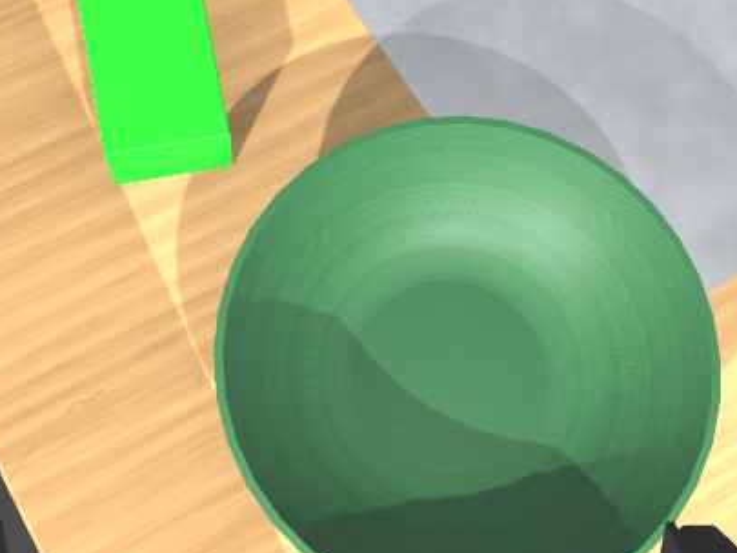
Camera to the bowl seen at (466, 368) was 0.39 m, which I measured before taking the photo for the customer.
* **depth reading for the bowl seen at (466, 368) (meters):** 0.39
